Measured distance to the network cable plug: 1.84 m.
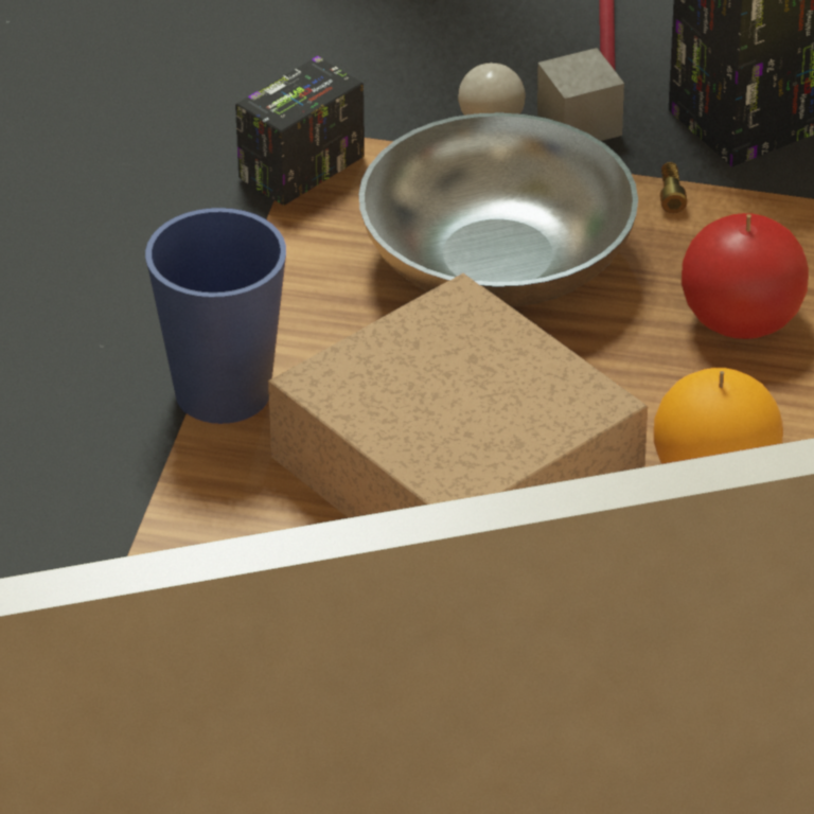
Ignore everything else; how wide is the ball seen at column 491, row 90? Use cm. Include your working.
Depth ~ 227.3 cm
Opposite edges: (459, 89), (522, 88)
Size in pixels = sqrt((522 - 459)**2 + (89 - 88)**2) = 63 px
Focal length ~ 3830 px
Real size = depth * size in pixels / focal length = 227.3 * 63 / 3830 = 3.7 cm
